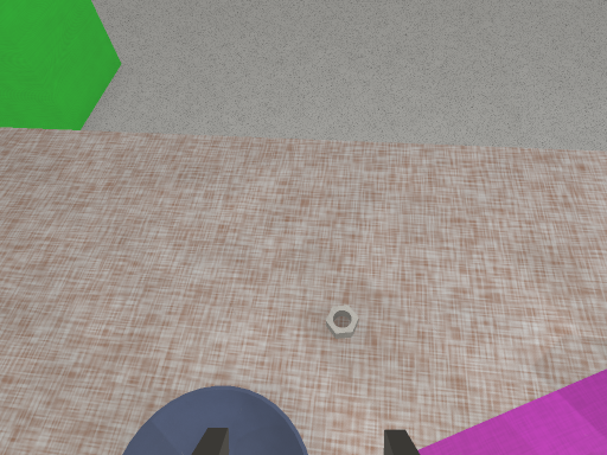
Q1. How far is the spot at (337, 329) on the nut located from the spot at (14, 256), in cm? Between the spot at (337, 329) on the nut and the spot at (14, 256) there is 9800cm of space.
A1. 9800cm can't be right. It looks like about 36cm.

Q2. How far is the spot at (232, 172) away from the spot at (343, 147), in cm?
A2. 13.8cm.

